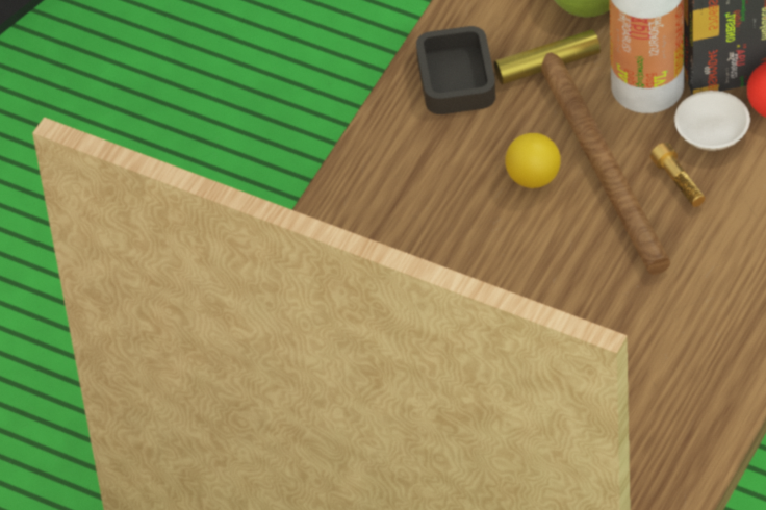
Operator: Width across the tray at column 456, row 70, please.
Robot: Around 8 centimeters across.
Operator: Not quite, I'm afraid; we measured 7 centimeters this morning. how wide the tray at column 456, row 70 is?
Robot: No need to estimate: it's 7 centimeters.
